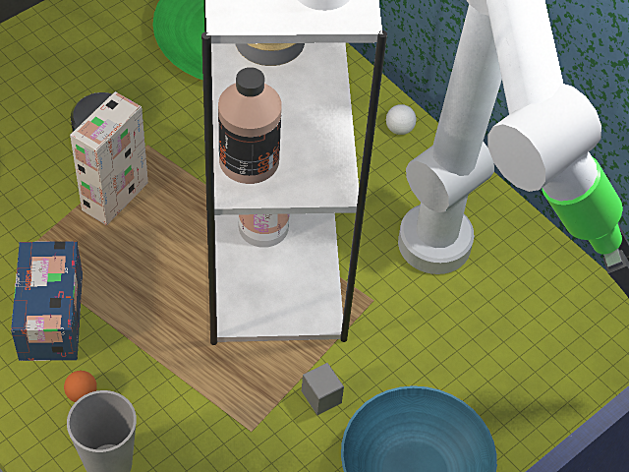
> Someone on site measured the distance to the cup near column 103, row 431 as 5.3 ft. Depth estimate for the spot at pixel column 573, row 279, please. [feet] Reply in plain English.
The depth is 6 ft.
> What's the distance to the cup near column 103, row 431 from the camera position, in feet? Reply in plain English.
5.3 ft.
